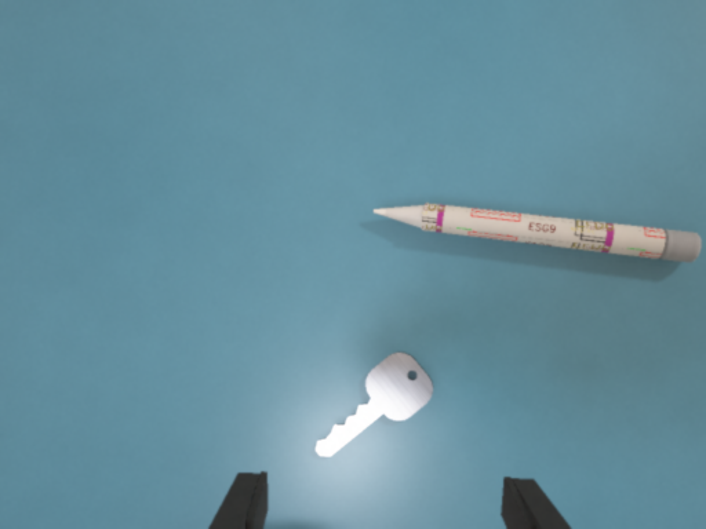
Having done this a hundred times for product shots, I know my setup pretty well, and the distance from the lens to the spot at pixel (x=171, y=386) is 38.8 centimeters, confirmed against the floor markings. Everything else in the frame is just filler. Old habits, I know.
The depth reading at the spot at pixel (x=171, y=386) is 38.8 centimeters.
